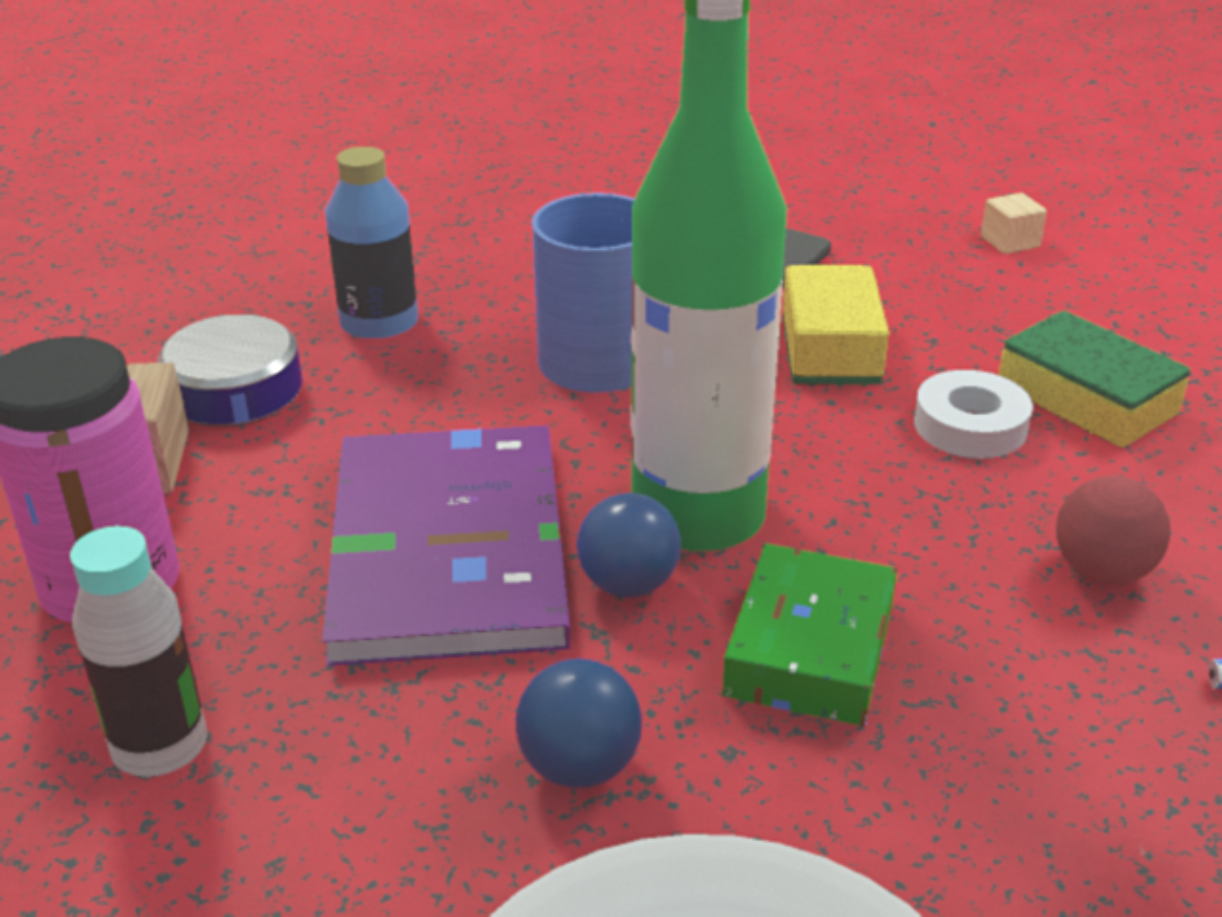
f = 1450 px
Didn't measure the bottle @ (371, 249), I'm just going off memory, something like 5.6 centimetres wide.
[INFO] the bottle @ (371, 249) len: 12.5 centimetres.
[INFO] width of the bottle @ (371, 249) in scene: 5.3 centimetres.
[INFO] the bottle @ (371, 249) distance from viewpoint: 93.8 centimetres.
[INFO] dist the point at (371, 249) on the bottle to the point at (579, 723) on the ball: 42.7 centimetres.
